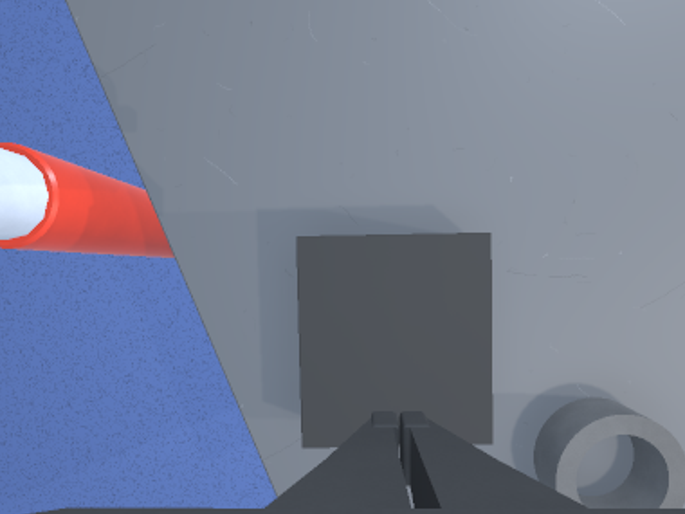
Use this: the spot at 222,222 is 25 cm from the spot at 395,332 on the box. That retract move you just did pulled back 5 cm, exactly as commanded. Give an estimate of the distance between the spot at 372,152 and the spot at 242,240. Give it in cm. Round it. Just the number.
19

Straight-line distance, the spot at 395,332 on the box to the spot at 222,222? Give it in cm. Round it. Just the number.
25

